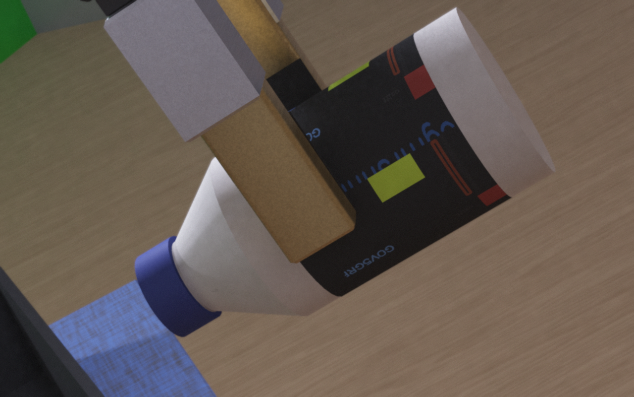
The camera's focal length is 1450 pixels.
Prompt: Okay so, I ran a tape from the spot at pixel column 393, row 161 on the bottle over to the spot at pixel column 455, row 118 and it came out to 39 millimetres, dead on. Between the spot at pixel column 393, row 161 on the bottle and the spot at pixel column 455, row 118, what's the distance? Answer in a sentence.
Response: The Euclidean distance from the spot at pixel column 393, row 161 on the bottle to the spot at pixel column 455, row 118 measures 39 millimetres.

